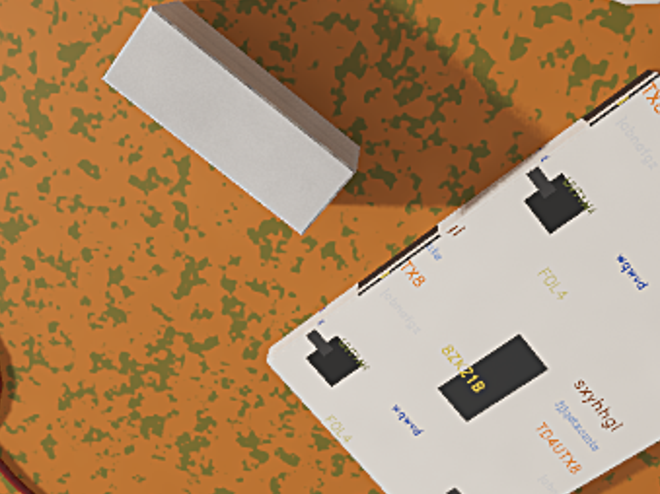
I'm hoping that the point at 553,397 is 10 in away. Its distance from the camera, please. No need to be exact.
14 in
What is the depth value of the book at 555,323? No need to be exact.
13 in
